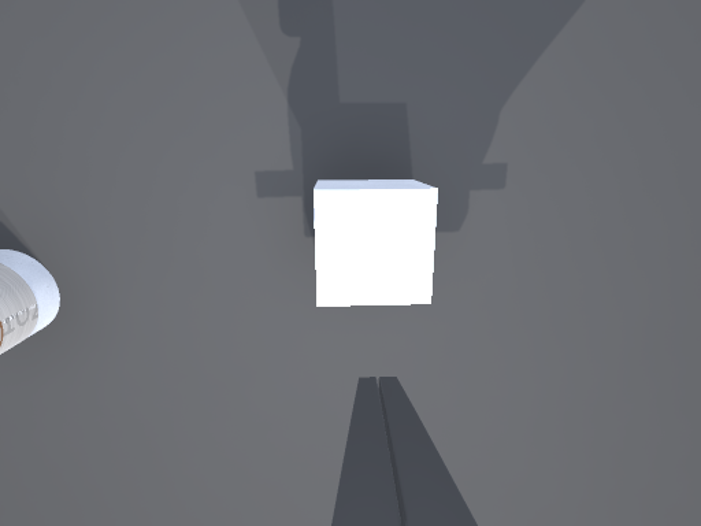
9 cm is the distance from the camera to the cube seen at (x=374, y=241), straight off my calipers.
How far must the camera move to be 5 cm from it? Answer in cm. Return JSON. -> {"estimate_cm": 4}
